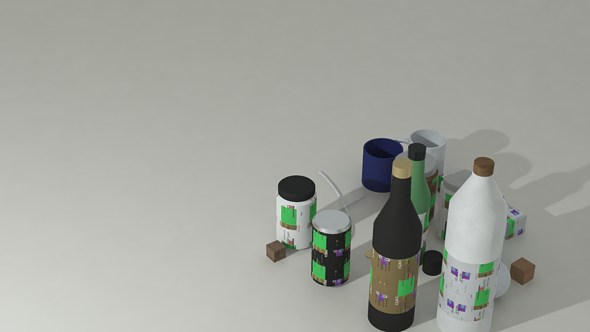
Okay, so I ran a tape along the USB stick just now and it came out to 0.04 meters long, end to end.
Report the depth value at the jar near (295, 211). 1.74 meters
